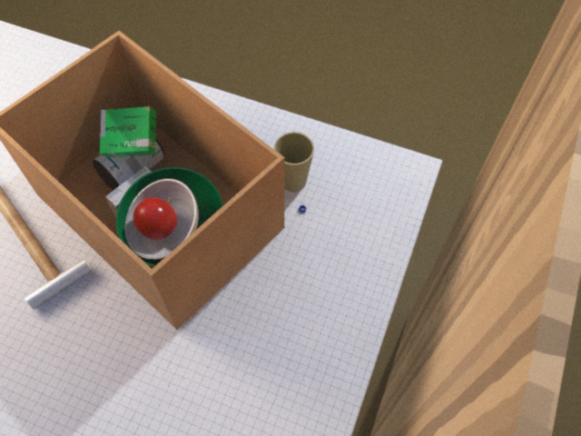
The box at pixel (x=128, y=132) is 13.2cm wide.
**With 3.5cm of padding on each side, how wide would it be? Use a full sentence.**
That would be 20.2cm.

